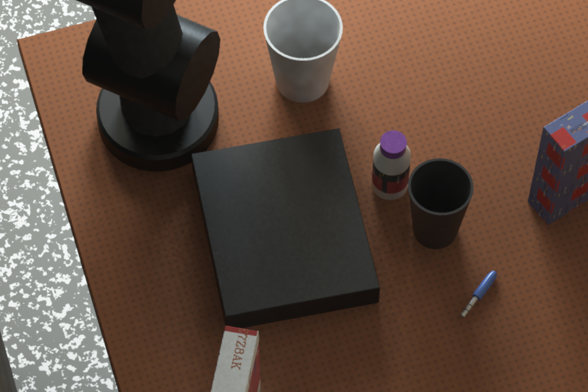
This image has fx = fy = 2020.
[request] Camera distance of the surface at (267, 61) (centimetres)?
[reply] approx. 244 cm
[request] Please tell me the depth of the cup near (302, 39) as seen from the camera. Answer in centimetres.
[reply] approx. 241 cm
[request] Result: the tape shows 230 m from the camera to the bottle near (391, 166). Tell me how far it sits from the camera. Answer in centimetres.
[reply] 230 m can't be right. It looks like about 228 cm.
